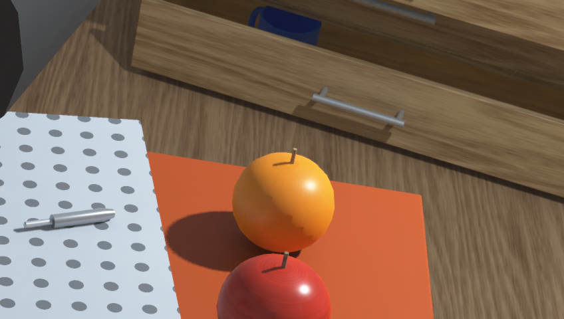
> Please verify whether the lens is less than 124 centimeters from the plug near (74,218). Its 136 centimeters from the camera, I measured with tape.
no
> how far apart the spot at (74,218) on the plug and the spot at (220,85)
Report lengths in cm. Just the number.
179
